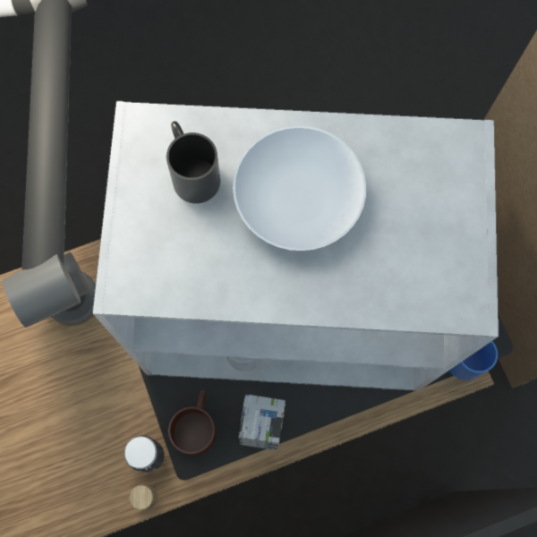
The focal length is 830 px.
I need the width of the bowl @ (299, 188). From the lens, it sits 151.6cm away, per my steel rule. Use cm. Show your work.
Distance from the camera = 151.6 cm (your figure)
Endpoints: (233, 188), (365, 188)
Size in pixels = 365 - 233 = 132 px
Real size = distance from the camera * size in pixels / focal length = 151.6 * 132 / 830 = 24.1 cm
